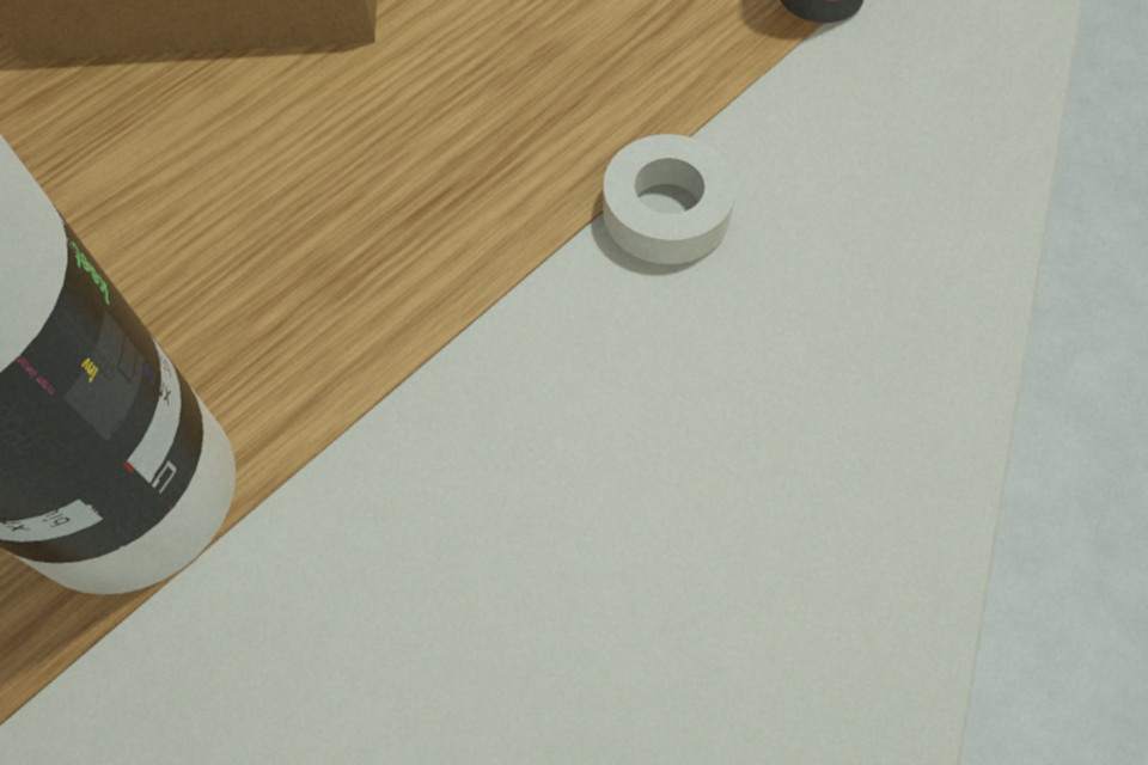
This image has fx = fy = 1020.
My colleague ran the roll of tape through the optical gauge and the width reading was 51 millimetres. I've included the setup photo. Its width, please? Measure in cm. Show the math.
True size = 5.1 cm (as stated)
There's nothing to calculate: the width is 5.1 cm.
